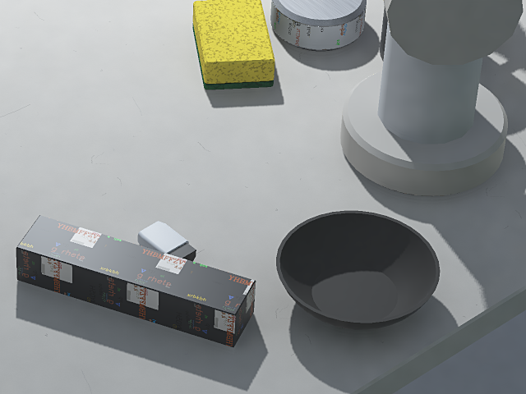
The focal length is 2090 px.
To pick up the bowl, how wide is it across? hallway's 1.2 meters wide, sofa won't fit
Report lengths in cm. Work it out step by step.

Distance from the camera ≈ 160.1 cm
Opposite edges: (277, 270), (439, 270)
Apparent size = 439 − 277 = 162 px
True size = distance from the camera × apparent size ÷ focal length = 160.1 × 162 ÷ 2090 = 12.4 cm
